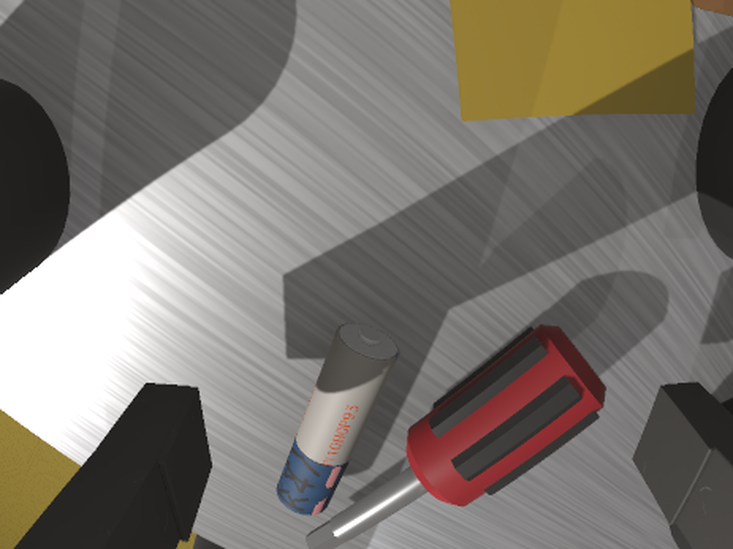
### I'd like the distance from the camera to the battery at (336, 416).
106 mm

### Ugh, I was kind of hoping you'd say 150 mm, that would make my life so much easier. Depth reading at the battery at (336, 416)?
106 mm

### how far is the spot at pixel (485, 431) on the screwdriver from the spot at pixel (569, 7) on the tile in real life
88 mm

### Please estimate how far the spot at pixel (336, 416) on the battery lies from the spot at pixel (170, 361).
43 mm

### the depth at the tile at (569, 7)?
87 mm

